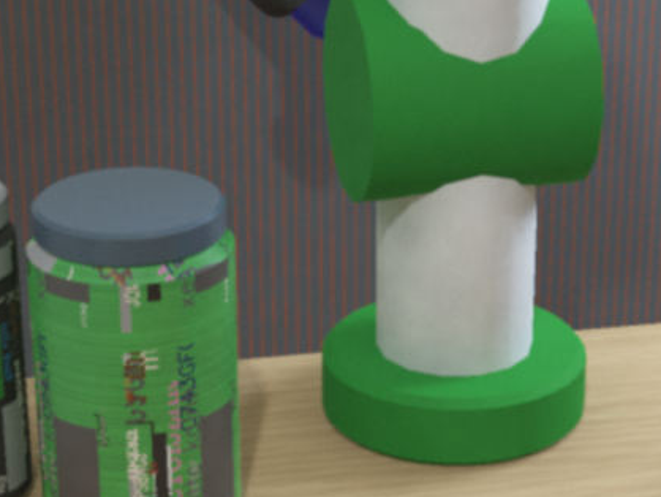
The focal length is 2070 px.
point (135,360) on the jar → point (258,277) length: 0.572 meters
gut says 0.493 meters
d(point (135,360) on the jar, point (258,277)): 0.572 meters
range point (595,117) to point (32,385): 0.316 meters
